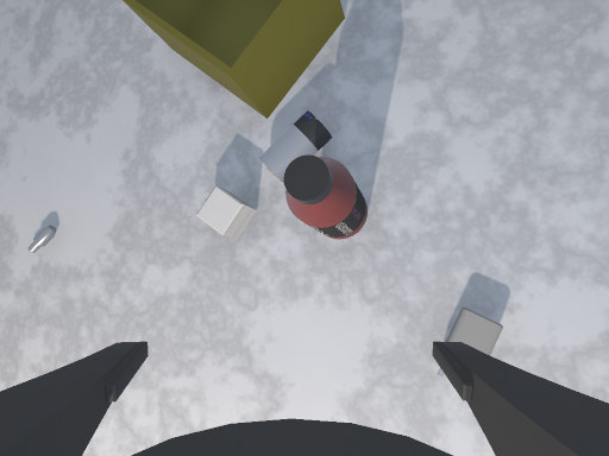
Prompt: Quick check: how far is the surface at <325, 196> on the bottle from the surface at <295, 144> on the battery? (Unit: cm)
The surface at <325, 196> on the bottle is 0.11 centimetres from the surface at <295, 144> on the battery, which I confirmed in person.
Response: It looks closer to 11 centimetres, so I'd double-check that 0.11 centimetres.

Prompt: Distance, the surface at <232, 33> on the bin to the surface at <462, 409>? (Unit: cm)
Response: Estimated: 41.2 centimetres.

